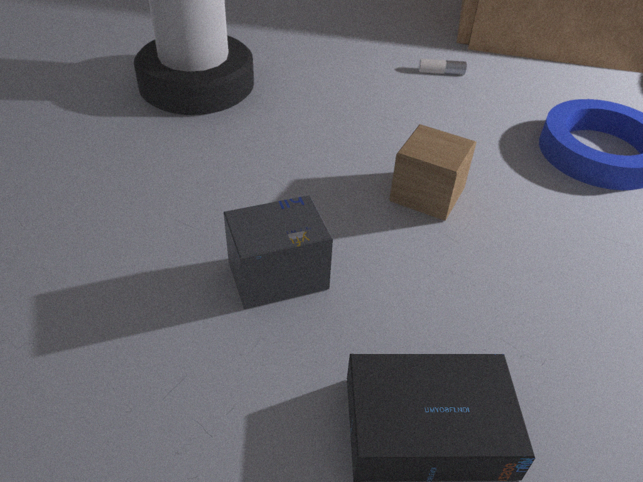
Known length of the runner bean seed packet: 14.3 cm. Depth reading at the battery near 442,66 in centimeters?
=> 63.5
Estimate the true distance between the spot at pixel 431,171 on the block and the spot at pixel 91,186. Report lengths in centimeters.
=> 27.5
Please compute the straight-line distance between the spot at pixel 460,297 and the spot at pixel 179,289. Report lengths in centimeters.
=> 19.6
